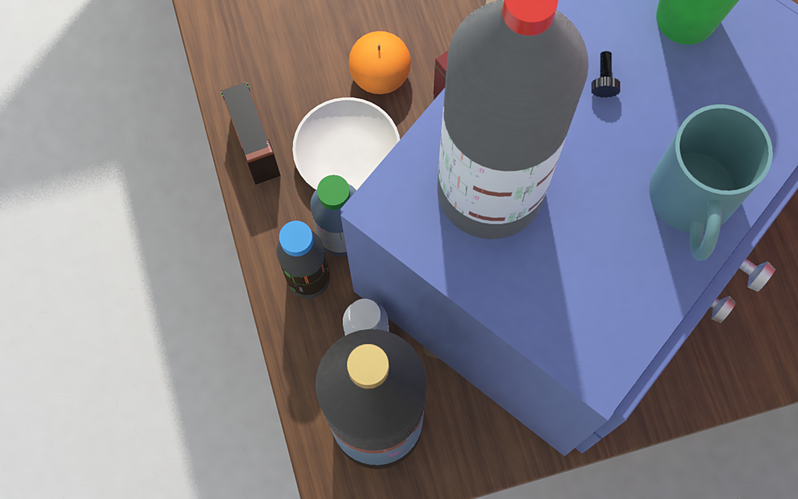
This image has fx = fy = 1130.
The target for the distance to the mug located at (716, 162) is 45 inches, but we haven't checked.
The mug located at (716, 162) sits 36.4 inches from the camera.
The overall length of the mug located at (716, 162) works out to 4.4 inches.
